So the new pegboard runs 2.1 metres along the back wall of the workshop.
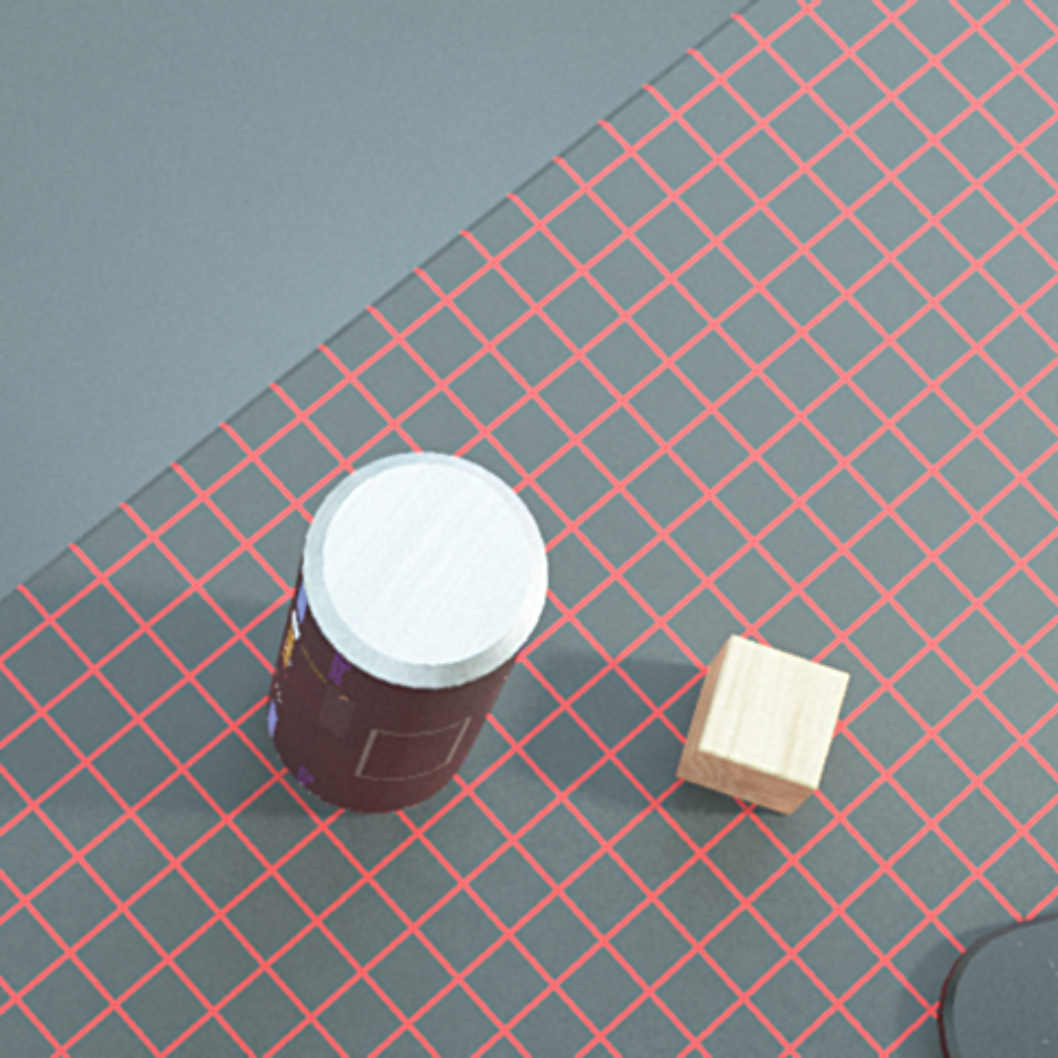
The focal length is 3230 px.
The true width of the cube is 0.034 metres.
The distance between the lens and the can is 0.689 metres.
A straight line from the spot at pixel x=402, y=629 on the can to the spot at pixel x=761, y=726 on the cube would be 0.144 metres long.
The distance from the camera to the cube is 0.801 metres.
